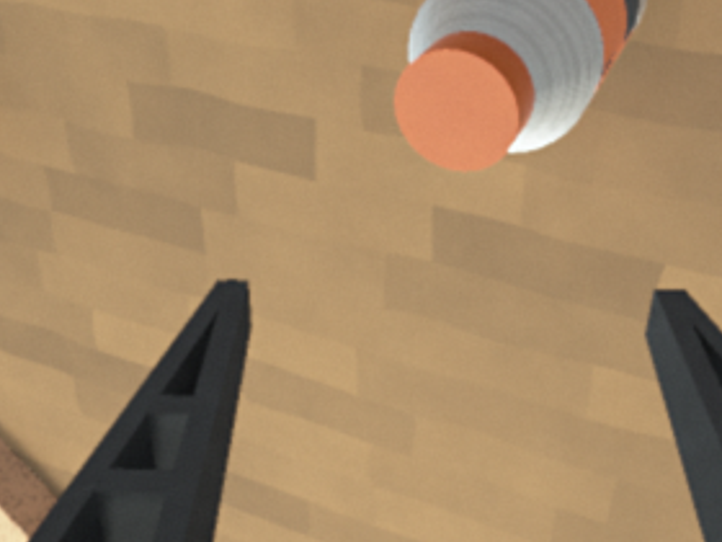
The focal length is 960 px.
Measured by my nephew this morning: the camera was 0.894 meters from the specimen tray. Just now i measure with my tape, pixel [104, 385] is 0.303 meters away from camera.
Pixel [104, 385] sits 0.303 meters from the camera.
